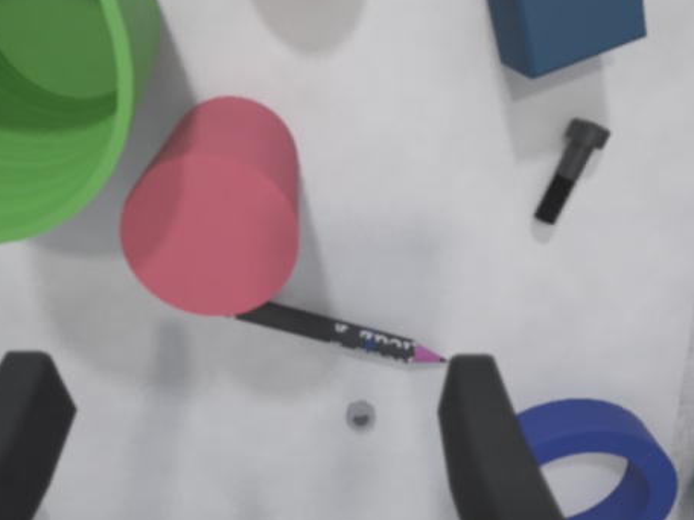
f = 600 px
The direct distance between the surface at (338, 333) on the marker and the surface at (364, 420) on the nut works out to 0.059 metres.
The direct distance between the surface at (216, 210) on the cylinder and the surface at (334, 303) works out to 0.112 metres.
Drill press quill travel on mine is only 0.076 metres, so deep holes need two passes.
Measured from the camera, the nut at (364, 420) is 0.296 metres away.
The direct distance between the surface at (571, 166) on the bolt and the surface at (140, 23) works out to 0.163 metres.
